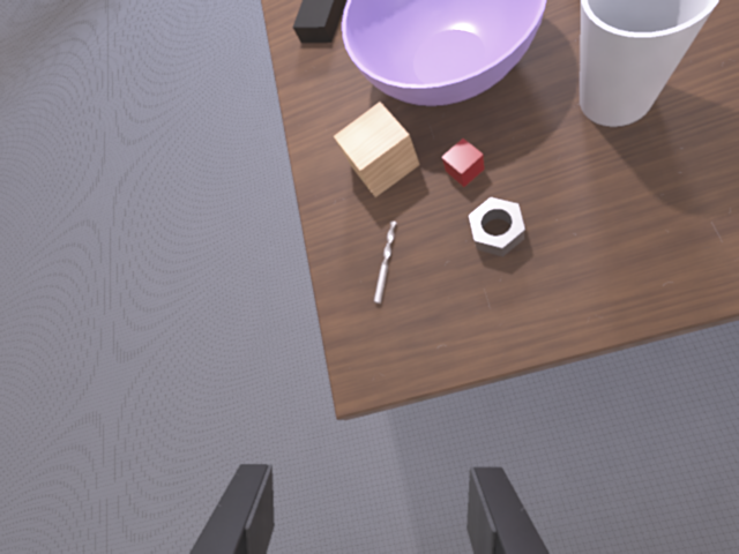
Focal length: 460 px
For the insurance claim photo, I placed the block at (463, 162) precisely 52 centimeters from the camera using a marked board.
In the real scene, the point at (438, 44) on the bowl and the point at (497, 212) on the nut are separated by 26.8 centimeters, point to point.
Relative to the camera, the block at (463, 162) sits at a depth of 52 centimeters.
